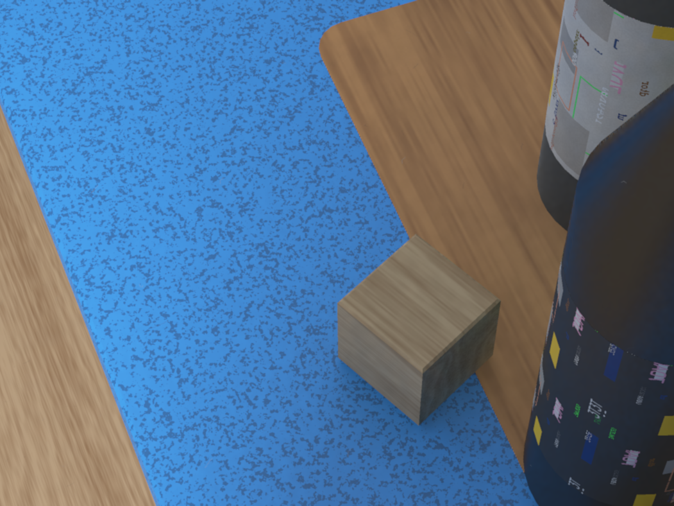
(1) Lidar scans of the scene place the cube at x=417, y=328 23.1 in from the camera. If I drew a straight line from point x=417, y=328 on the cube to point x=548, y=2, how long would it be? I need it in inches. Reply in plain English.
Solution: The 3D distance between point x=417, y=328 on the cube and point x=548, y=2 comes to 8.5 in.
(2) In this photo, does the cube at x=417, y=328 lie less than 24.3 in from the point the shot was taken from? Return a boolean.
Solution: true
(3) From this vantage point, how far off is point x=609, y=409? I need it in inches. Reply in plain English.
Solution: The z-distance from the camera to point x=609, y=409 is 19.8 in.
